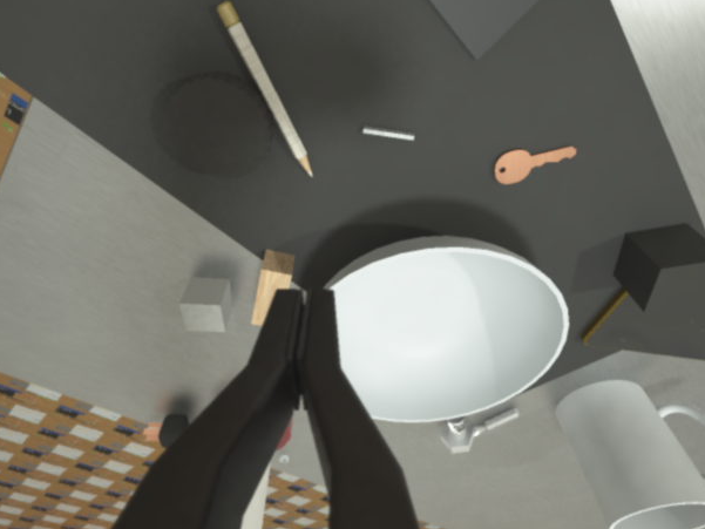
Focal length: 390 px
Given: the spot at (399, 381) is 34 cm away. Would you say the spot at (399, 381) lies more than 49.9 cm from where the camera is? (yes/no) No
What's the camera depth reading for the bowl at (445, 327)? Approximately 32.9 cm
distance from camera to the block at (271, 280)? Approximately 26.8 cm
